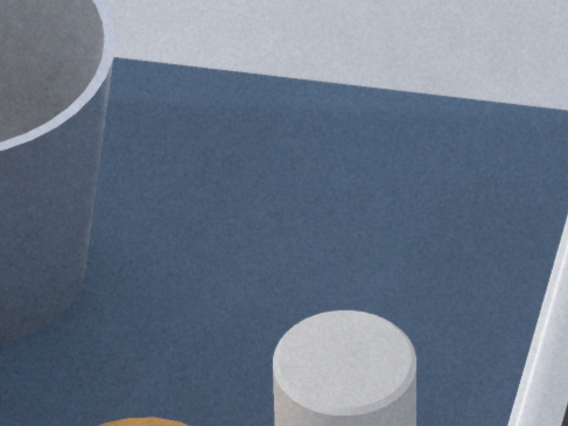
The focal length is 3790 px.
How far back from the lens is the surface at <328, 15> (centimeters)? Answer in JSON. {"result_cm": 244.3}
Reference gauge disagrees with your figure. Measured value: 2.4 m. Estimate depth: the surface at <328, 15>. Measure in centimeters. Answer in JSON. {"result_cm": 240}
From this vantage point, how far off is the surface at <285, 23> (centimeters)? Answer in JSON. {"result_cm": 239.5}
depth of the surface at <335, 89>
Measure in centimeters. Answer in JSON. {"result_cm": 108.7}
